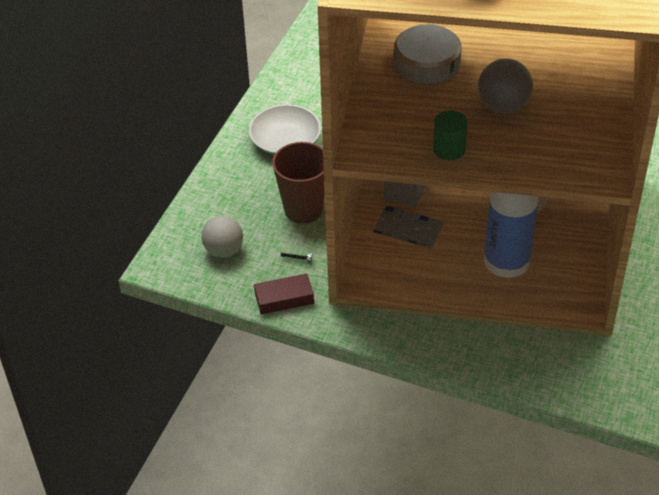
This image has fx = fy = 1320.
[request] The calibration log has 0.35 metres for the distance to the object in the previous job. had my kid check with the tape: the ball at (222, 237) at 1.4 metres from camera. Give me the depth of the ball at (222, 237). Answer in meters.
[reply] 1.4 metres.
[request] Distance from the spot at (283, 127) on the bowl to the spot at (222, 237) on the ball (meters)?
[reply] About 0.22 metres.
